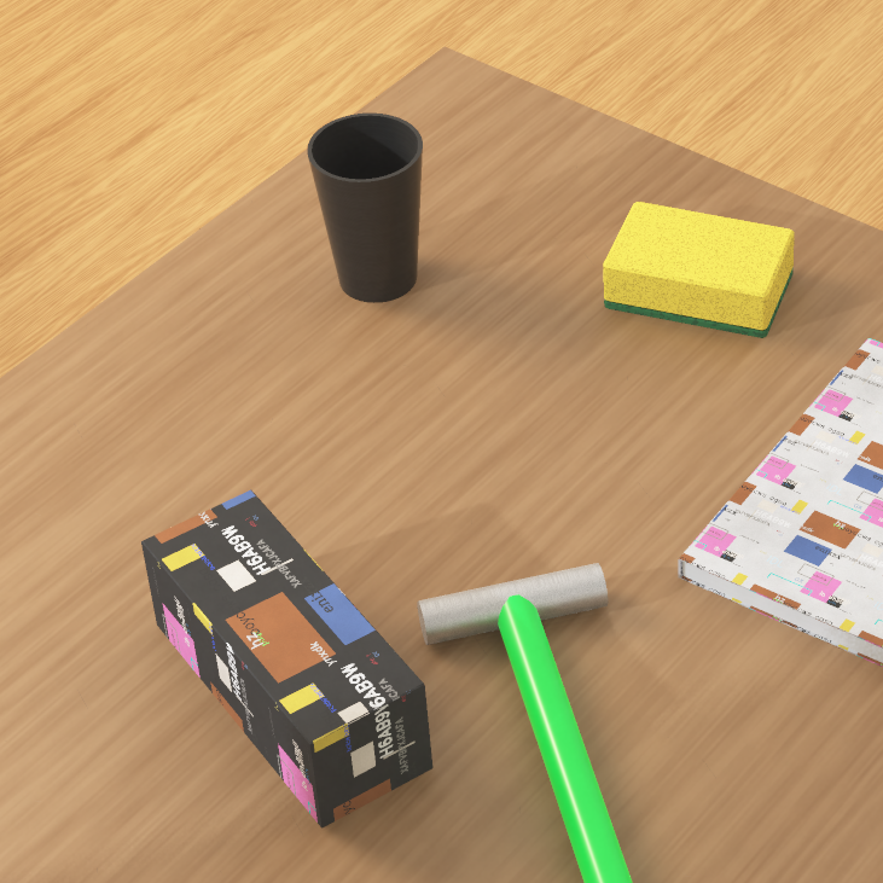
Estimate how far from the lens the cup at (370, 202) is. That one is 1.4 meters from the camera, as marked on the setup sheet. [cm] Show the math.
Distance from the camera = 140.0 cm (given)
So the depth is 140.0 cm.
